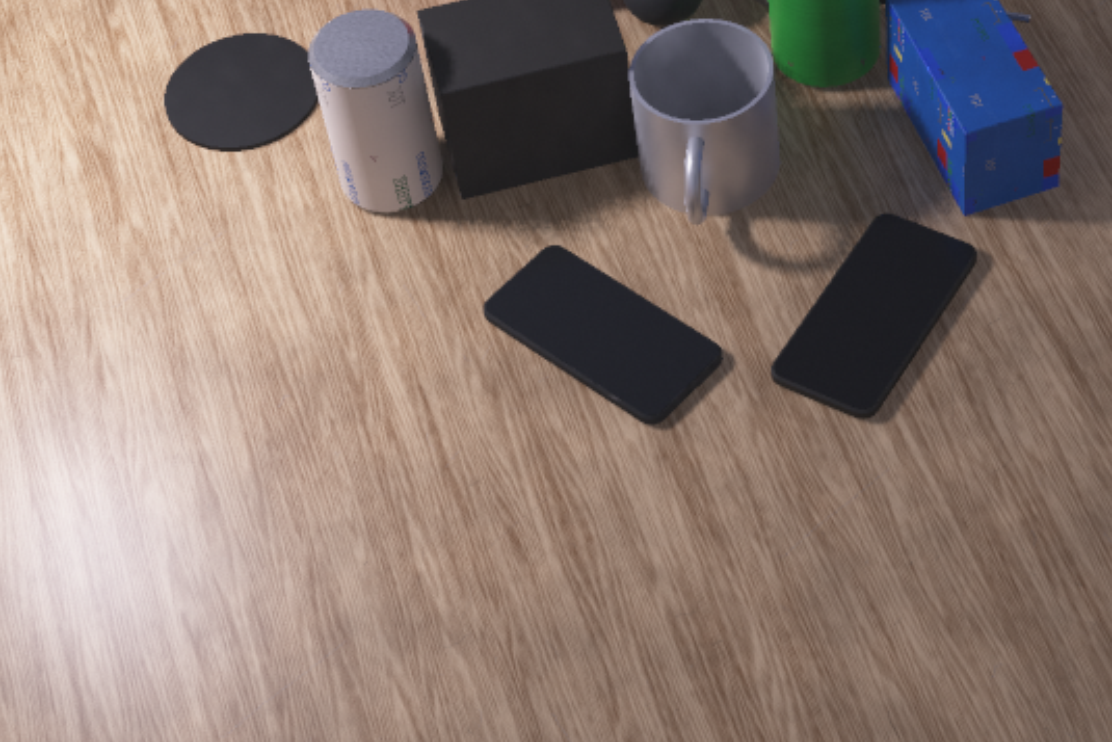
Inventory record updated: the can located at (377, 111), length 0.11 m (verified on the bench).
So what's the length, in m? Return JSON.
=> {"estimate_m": 0.11}
